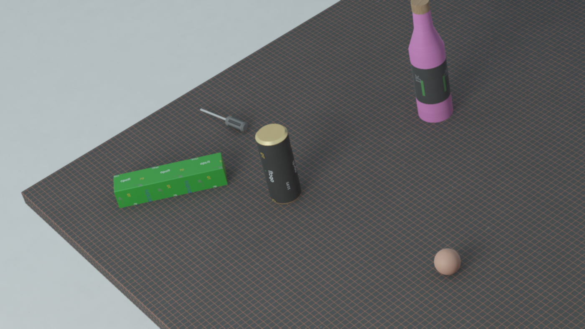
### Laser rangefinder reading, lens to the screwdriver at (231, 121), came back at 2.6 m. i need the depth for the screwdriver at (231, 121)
Based on your figure, 2.6 m.

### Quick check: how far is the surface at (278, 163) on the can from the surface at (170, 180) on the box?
0.23 m

